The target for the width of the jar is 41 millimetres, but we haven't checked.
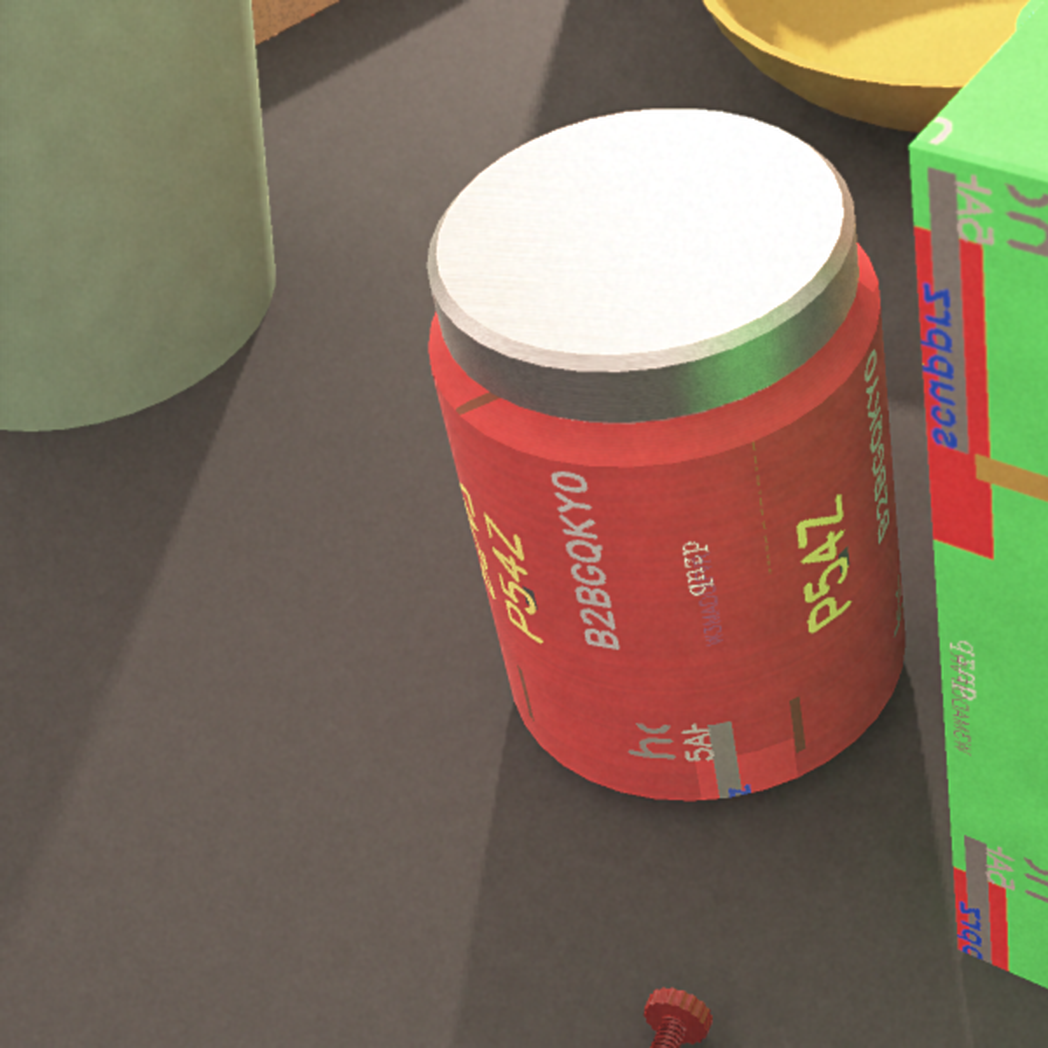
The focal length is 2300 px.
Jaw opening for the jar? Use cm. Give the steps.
Depth ≈ 41.5 cm
Edge pixels: (459, 471), (889, 438)
Span in pixels = √((889 − 459)² + (471 − 438)²) = 431 px
True span = depth × span in pixels ÷ focal length = 41.5 × 431 ÷ 2300 = 7.8 cm
